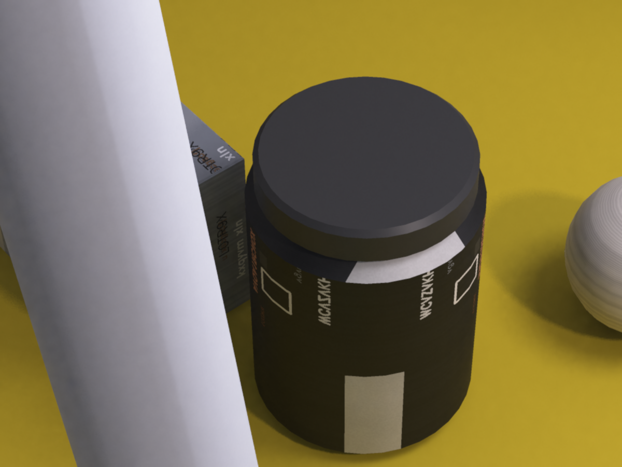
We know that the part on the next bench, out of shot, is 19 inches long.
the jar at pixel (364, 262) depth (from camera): 23 inches
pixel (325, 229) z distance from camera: 22 inches
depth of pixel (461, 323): 24 inches
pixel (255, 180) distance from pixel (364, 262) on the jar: 2 inches
